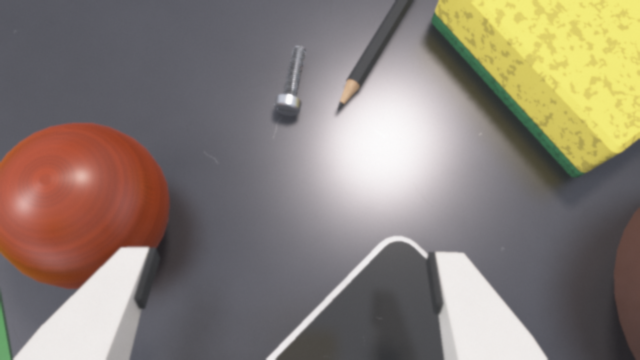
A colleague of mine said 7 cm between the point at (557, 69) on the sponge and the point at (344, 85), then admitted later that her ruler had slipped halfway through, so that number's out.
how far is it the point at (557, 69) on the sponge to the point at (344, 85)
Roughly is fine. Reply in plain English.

About 9 cm.

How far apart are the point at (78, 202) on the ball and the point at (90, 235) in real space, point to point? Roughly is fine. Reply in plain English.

Around 1 cm.

